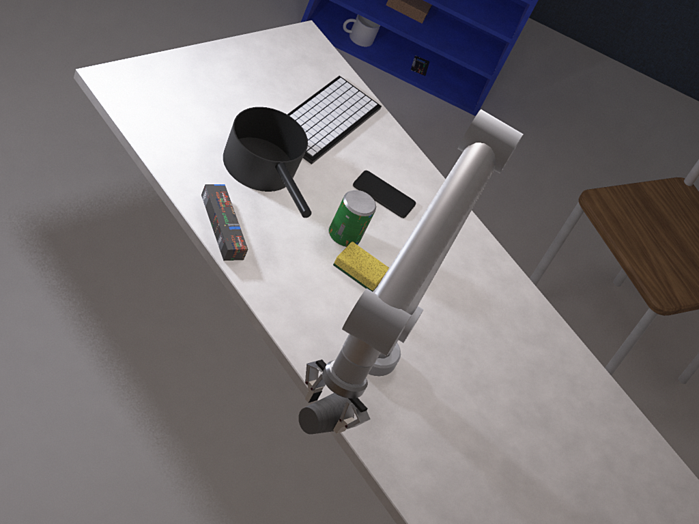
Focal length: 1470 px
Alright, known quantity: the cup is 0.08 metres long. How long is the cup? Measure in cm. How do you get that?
Actual size ~ 8.0 cm, as given
No estimate is needed, so the answer is 8.0 cm.
